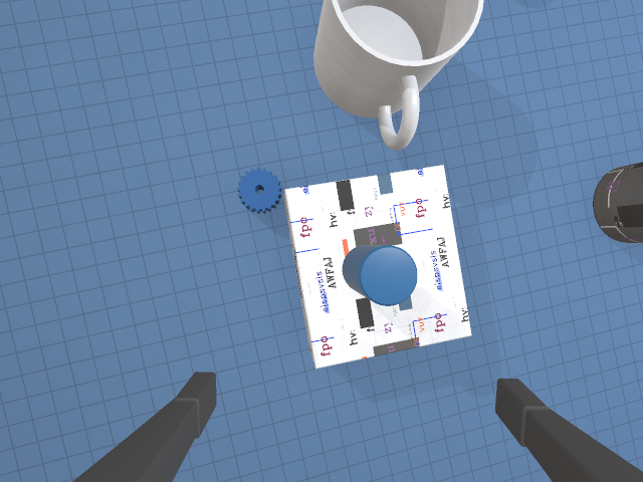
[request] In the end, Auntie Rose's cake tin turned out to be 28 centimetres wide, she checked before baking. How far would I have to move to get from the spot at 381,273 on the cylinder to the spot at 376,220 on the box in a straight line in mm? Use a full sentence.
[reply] Measured in 3D, the distance from the spot at 381,273 on the cylinder to the spot at 376,220 on the box is 61 mm.
